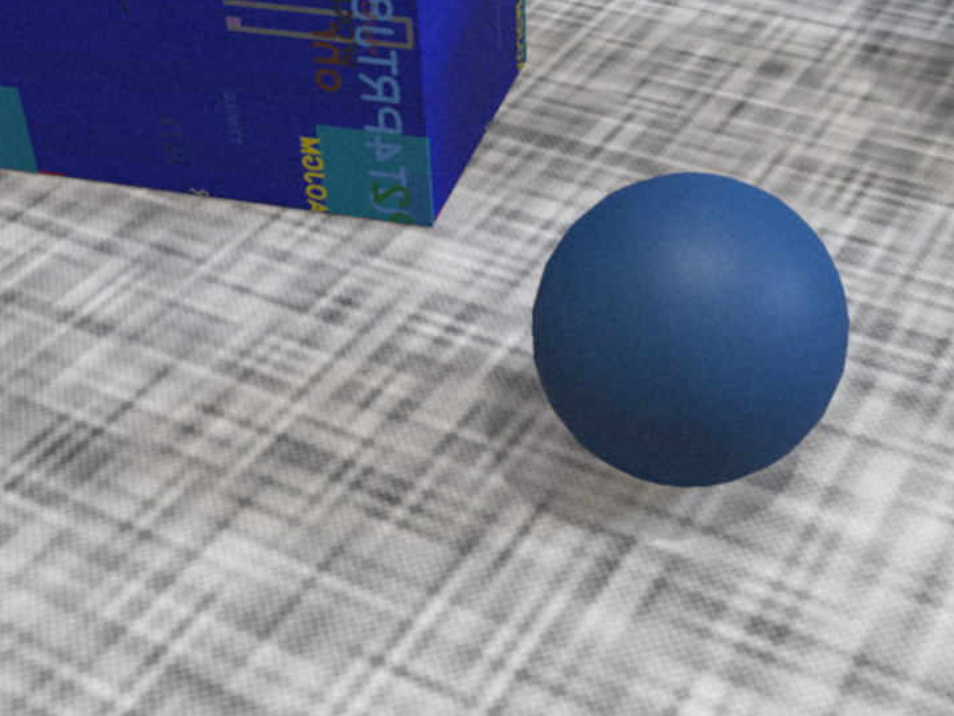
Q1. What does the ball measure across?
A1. Just about 4.1 cm.

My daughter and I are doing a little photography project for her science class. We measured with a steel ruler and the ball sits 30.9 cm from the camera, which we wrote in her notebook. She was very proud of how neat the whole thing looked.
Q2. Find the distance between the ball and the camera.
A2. From what you told me, 30.9 cm.

